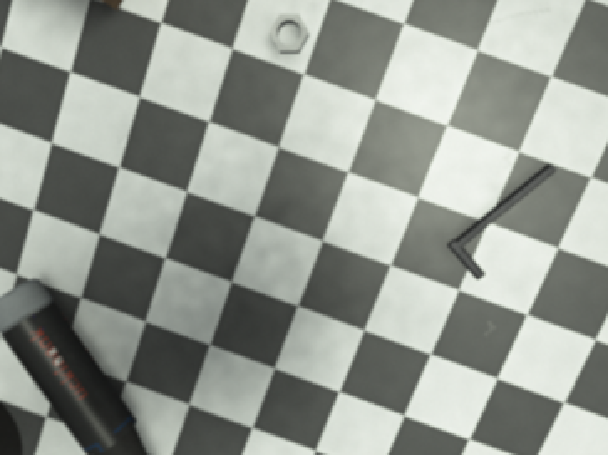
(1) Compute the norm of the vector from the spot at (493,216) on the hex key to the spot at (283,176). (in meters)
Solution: 0.062
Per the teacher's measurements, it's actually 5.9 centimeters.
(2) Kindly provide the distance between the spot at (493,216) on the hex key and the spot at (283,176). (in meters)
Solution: 0.059
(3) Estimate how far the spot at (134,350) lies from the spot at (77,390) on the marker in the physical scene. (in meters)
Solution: 0.021
